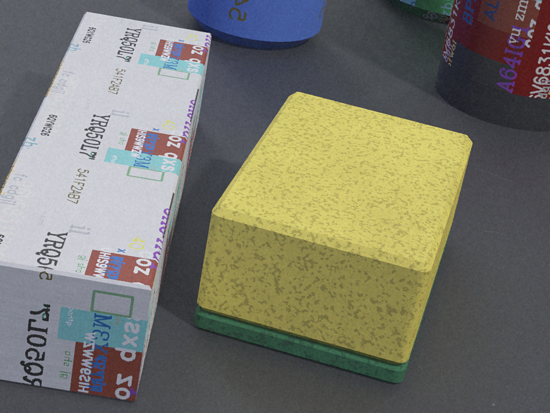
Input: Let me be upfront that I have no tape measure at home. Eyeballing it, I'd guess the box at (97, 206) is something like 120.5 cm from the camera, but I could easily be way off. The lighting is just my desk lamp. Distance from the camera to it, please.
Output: ~40.1 cm
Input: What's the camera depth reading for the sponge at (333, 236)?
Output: ~40 cm
